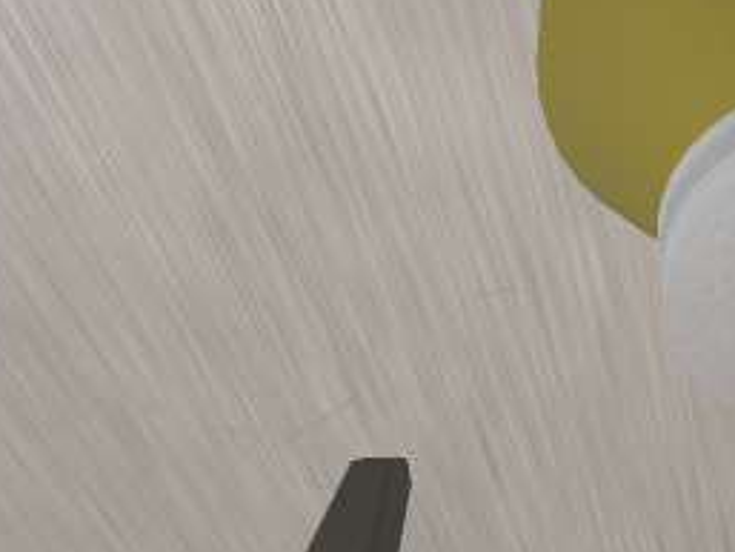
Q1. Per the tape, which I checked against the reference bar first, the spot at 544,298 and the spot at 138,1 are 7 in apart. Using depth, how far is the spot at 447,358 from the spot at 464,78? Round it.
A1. ~5 in.

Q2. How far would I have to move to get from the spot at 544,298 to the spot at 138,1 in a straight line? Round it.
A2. 7 in.

